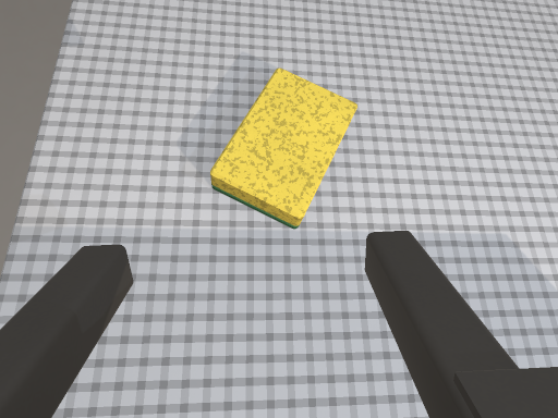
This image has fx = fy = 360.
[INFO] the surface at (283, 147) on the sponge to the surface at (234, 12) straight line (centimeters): 16.9
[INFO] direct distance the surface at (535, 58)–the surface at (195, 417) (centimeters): 44.8
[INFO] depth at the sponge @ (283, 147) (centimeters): 26.6
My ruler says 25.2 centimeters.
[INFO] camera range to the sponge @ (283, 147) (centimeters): 25.2
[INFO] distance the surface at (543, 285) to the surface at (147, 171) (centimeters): 29.8
